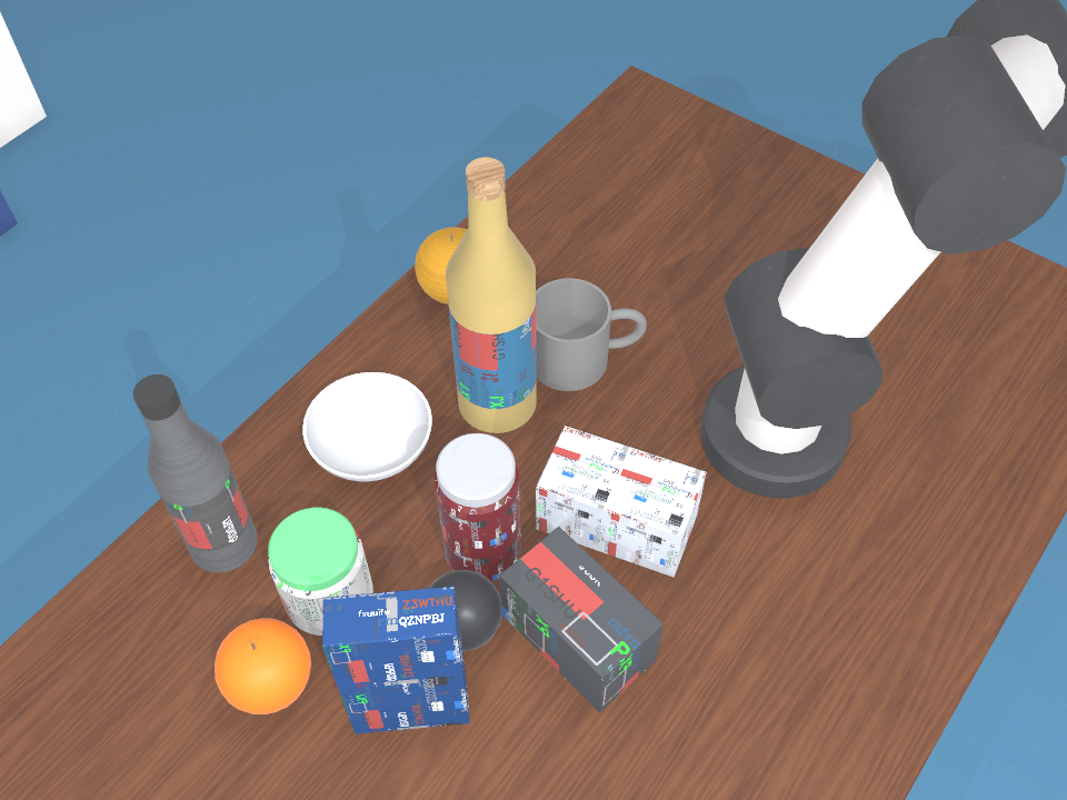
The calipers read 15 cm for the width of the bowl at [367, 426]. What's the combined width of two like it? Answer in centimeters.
30 cm

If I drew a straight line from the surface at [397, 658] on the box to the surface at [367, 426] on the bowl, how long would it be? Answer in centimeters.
41.9 cm

